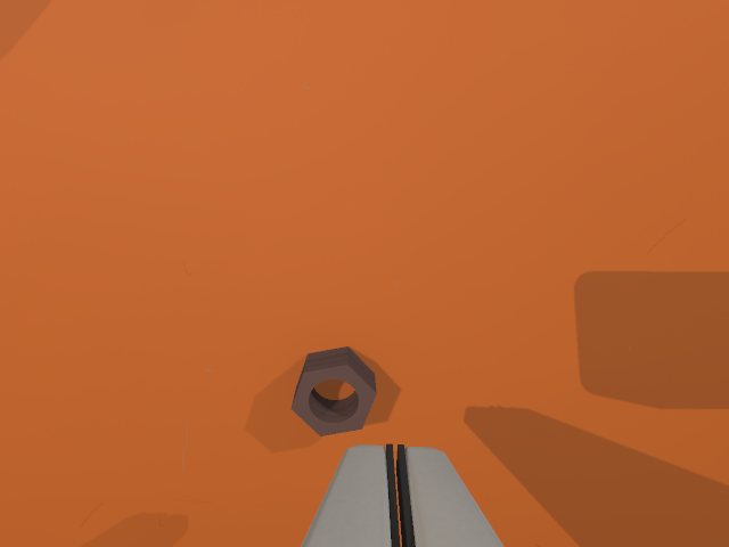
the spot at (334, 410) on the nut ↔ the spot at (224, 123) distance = 7.7 cm.
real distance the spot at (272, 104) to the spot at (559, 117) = 6.7 cm.
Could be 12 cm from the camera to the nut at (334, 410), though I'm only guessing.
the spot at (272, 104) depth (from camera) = 9.7 cm.
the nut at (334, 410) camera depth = 11.5 cm.
